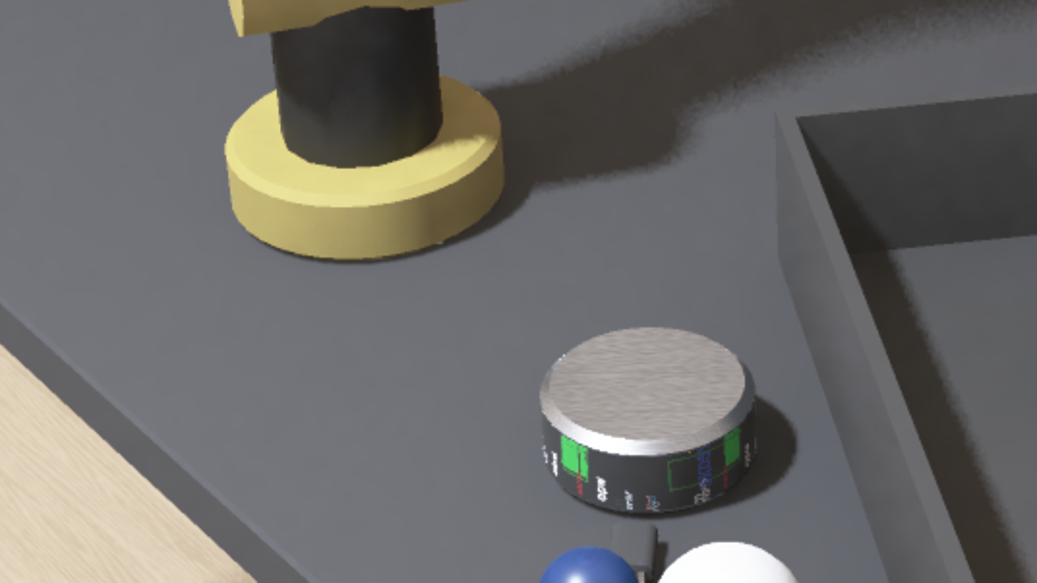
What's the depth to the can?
1.052m.

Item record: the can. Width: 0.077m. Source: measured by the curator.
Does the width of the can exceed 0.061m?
Yep.

